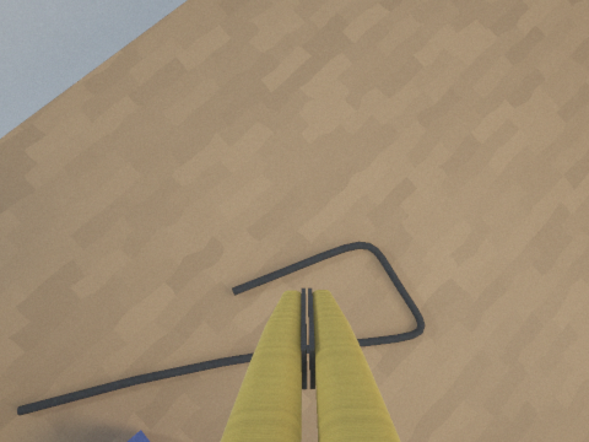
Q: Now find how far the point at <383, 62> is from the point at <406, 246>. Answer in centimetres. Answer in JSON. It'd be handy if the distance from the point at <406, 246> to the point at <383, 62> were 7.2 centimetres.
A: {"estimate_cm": 16.7}
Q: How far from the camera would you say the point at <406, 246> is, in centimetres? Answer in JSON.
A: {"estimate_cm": 32.3}
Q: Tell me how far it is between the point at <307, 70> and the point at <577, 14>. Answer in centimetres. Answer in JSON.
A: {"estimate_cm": 28.4}
